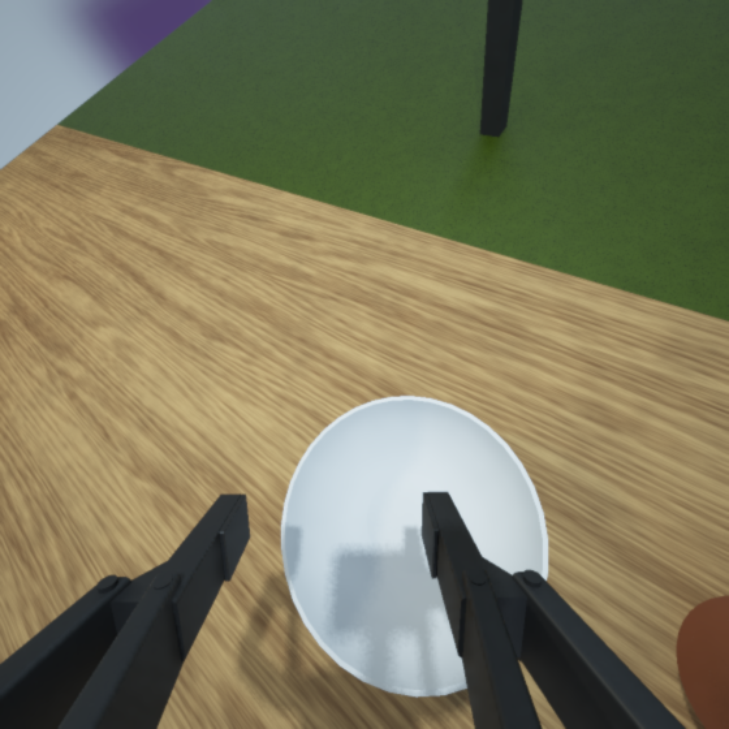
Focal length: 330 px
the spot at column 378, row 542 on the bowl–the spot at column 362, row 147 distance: 191.7cm
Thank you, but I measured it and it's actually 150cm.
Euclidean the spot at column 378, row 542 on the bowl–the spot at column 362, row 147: 150cm
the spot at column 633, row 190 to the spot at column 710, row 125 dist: 32.8cm
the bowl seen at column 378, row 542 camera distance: 21.9cm
